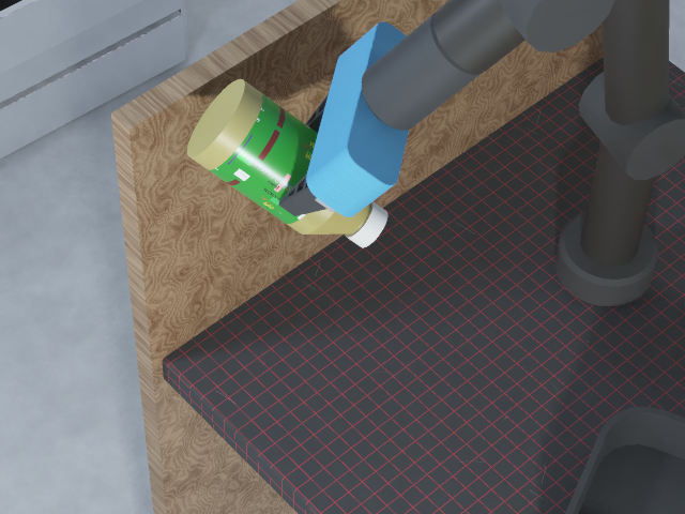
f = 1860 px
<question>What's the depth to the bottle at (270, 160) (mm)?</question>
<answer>It's 1198 mm away.</answer>
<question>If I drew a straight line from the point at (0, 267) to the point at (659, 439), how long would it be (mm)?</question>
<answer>Approximately 1369 mm.</answer>
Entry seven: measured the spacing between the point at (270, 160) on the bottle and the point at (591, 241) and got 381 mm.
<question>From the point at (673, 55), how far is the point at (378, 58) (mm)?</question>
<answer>1751 mm</answer>
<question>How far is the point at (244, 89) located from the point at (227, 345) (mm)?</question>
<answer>It comes to 337 mm.</answer>
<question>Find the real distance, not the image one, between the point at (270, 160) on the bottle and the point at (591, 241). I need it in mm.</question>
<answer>381 mm</answer>
